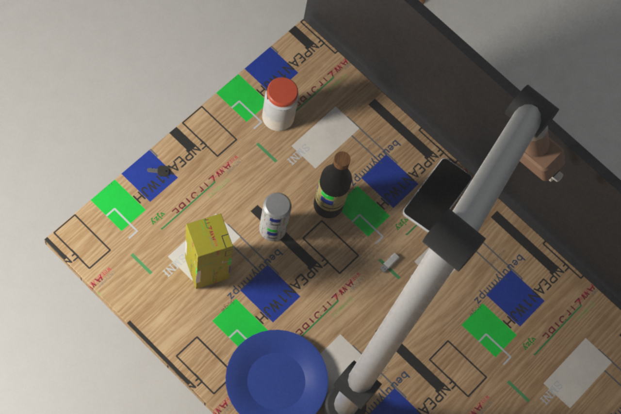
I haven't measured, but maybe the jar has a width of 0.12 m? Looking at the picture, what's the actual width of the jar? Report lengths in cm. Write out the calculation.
Distance from the camera ≈ 254.6 cm
Edges: (264, 101), (296, 106)
Size in pixels = √((296 − 264)² + (106 − 101)²) = 32 px
Focal length ≈ 1300 px
Physical size = distance from the camera × size in pixels ÷ focal length = 254.6 × 32 ÷ 1300 = 6.3 cm
